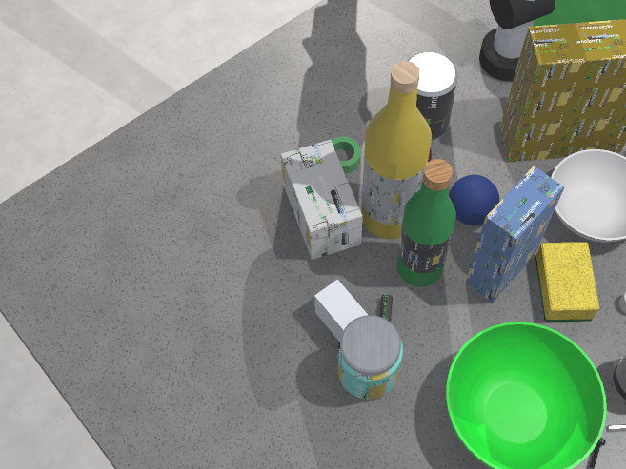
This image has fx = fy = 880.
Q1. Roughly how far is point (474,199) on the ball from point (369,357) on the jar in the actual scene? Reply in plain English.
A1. Straight-line distance, point (474,199) on the ball to point (369,357) on the jar: 26.2 centimeters.

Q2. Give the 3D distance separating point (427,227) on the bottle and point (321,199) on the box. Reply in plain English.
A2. Between point (427,227) on the bottle and point (321,199) on the box, the distance is 16.1 centimeters.

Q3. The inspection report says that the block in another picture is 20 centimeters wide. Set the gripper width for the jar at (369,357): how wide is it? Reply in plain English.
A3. In reality, the jar at (369,357) is 7.2 centimeters wide.

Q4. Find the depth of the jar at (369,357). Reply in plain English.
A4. Relative to the camera, the jar at (369,357) sits at a depth of 97.4 centimeters.

